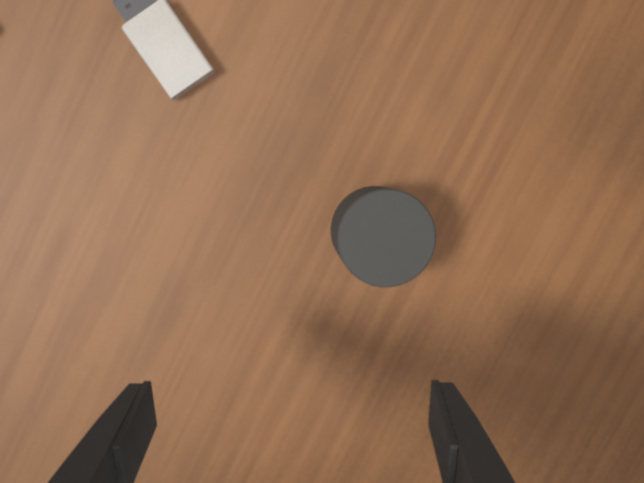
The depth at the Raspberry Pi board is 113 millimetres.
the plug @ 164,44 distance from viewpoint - 209 millimetres
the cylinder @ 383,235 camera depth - 203 millimetres
